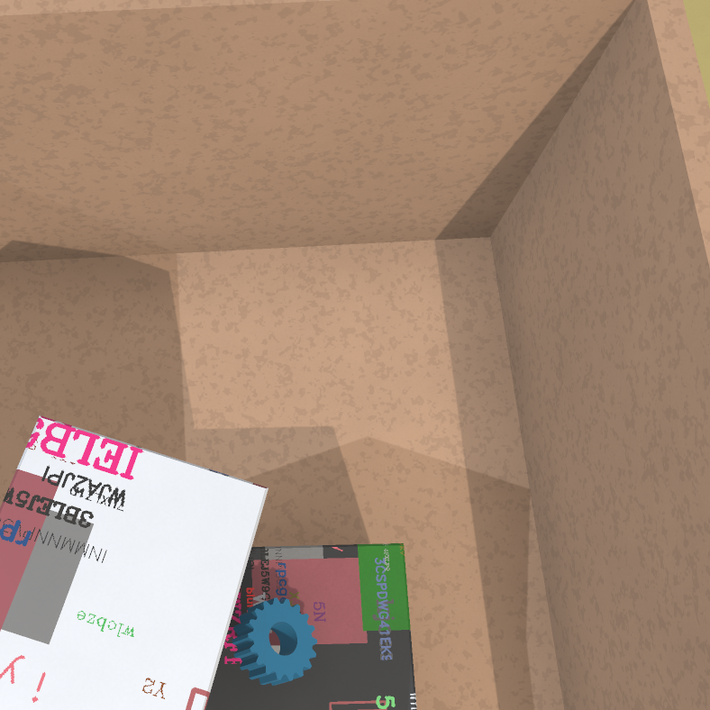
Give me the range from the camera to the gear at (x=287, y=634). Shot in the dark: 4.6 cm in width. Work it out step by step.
Actual size ≈ 2.7 cm
Edge pixels: (234, 655), (313, 628)
Size in the image = √((313 − 234)² + (655 − 628)²) = 83 px
Focal length ≈ 940 px
Distance from the camera = focal length × actual size / size in the image = 940 × 2.7 / 83 = 30.6 cm
